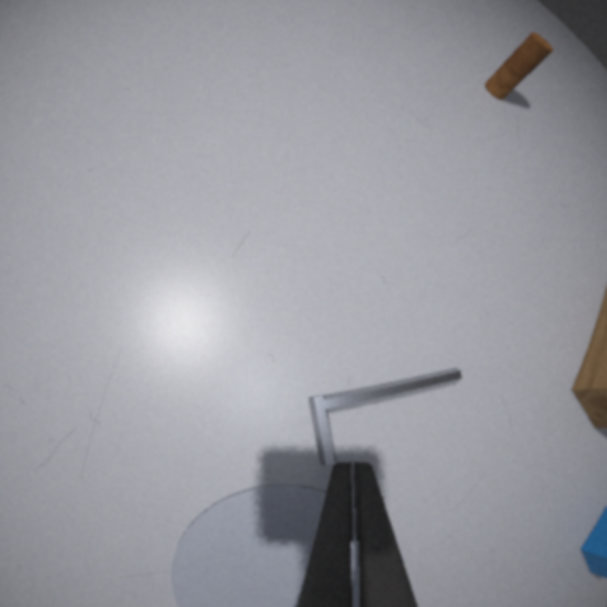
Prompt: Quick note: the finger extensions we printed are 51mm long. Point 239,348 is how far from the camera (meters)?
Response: 0.127 meters

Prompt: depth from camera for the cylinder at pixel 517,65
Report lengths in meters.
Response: 0.171 meters

